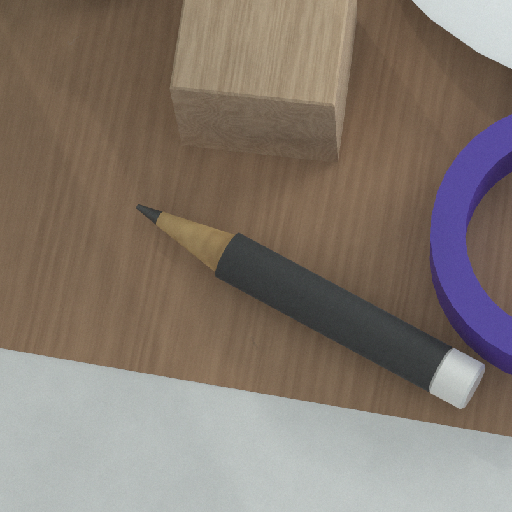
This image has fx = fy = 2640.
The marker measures 1.8 centimeters across.
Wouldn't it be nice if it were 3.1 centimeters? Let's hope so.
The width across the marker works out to 1.8 centimeters.
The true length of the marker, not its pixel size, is 14.2 centimeters.
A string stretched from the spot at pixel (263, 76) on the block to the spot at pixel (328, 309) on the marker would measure 8.7 centimeters.
